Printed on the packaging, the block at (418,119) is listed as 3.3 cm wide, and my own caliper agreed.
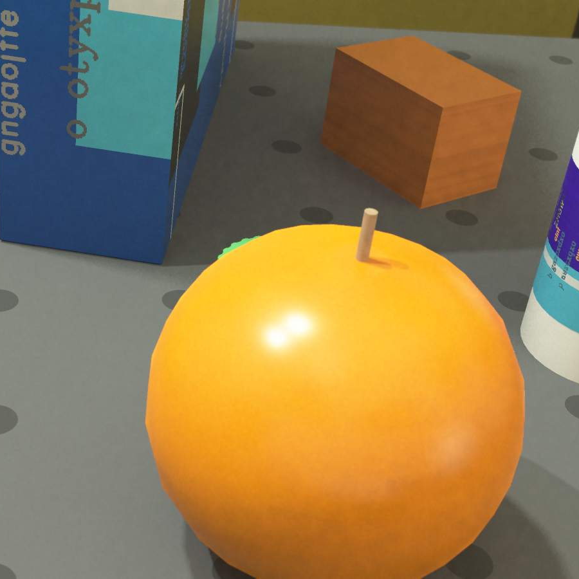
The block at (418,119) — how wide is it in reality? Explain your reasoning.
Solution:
Actual span ≈ 3.3 cm (given)
Answer: 3.3 cm
